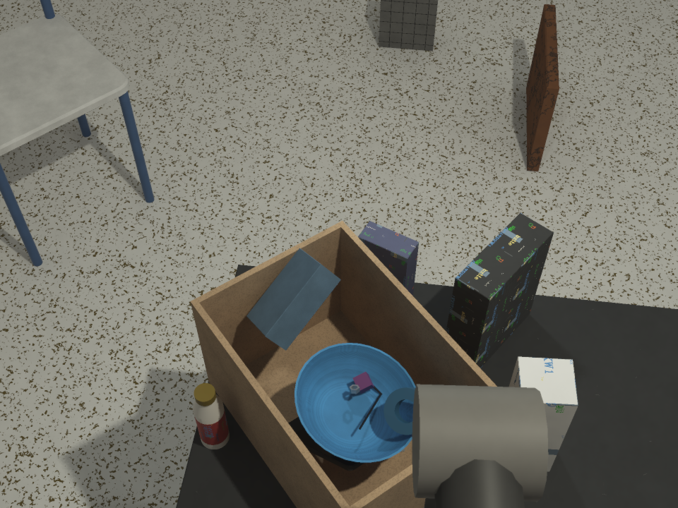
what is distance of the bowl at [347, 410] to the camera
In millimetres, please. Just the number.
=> 1232
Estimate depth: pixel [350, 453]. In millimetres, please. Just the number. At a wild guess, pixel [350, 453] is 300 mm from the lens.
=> 1181
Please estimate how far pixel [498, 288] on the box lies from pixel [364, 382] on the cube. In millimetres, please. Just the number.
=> 231
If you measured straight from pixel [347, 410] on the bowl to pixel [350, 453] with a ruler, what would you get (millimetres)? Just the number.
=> 71
